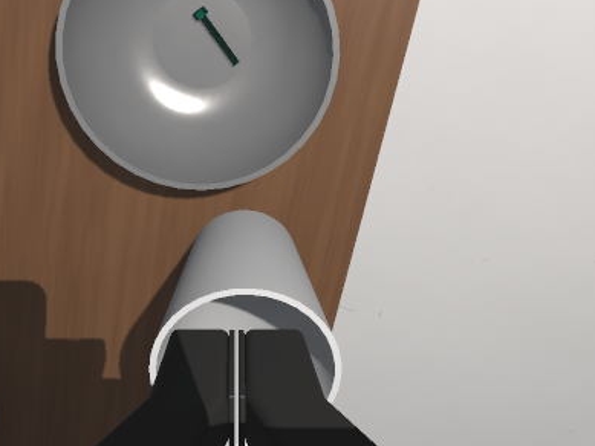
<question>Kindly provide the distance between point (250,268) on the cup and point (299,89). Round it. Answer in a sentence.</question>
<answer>It comes to 10 cm.</answer>
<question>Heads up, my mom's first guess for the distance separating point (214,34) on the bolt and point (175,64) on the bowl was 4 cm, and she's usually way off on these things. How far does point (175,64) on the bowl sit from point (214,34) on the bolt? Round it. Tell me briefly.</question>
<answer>About 3 cm.</answer>
